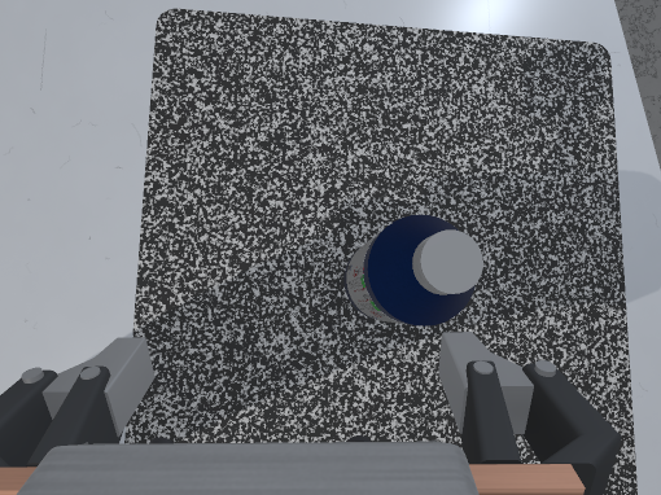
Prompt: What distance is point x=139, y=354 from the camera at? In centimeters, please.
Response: 12.1

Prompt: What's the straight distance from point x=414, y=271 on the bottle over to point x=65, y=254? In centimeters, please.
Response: 26.1

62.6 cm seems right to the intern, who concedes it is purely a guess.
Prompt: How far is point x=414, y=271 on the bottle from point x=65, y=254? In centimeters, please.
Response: 26.1

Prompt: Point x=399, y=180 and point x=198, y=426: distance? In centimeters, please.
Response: 24.4

